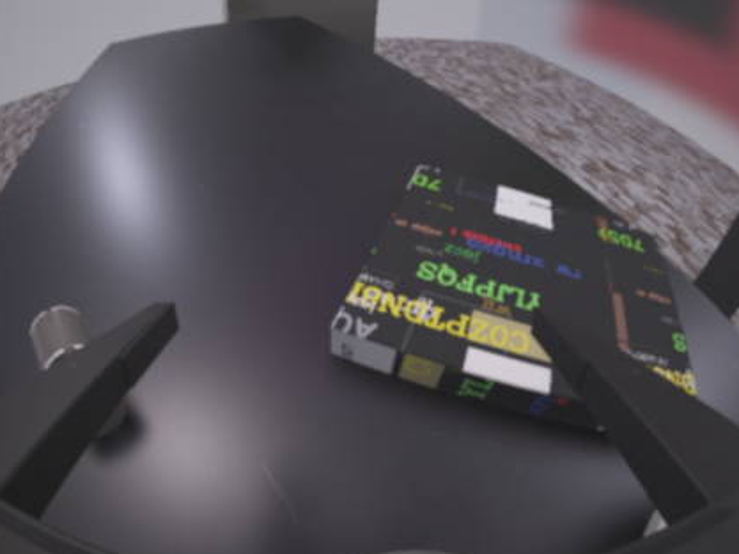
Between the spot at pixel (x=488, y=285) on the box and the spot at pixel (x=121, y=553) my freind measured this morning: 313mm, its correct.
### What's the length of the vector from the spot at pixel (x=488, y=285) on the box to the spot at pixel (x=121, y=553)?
313mm.

